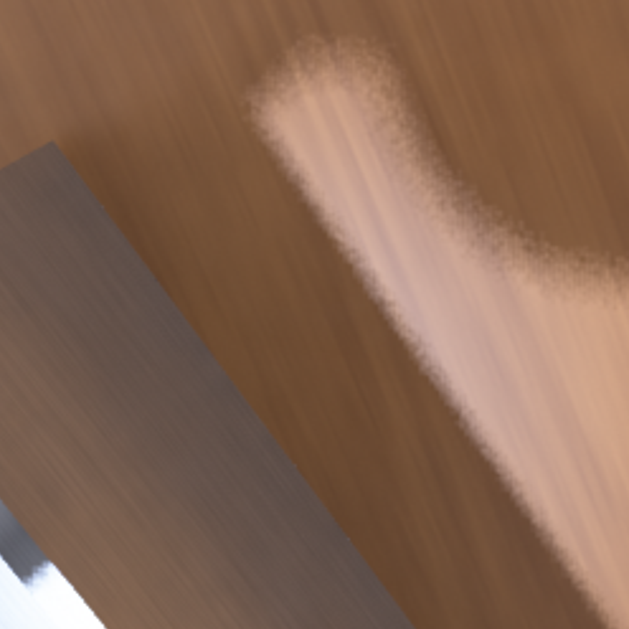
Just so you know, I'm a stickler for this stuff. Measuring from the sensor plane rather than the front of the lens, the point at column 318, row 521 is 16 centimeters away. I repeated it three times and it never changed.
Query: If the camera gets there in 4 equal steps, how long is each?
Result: 4 centimeters
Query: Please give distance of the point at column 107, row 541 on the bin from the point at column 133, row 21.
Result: 7.3 centimeters
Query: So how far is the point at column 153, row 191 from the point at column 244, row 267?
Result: 1.8 centimeters
